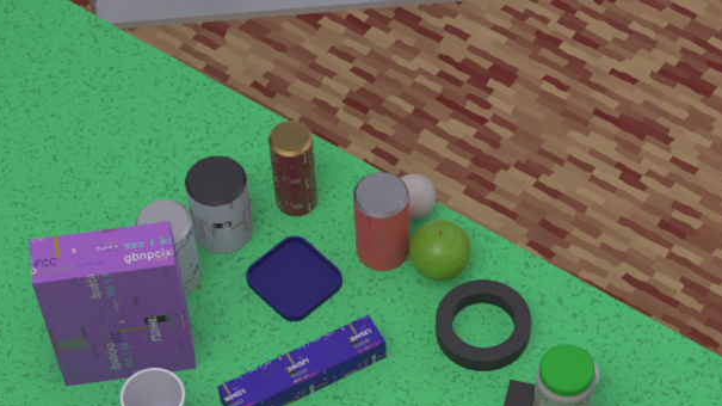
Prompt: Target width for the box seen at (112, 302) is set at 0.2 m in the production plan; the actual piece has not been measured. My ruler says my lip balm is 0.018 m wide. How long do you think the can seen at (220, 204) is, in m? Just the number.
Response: 0.12

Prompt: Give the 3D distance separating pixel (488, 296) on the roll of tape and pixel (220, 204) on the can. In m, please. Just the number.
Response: 0.34

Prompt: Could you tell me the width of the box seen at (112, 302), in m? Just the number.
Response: 0.16

